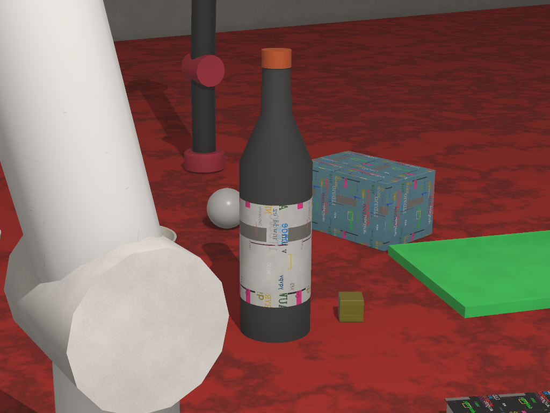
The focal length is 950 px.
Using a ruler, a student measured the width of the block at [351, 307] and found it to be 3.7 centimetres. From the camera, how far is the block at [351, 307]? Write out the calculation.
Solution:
Actual size ≈ 3.7 cm (your figure)
Endpoints: (338, 307), (363, 307)
Size in pixels = 363 − 338 = 25 px
Depth = focal length × actual size / size in pixels = 950 × 3.7 / 25 = 140.6 cm
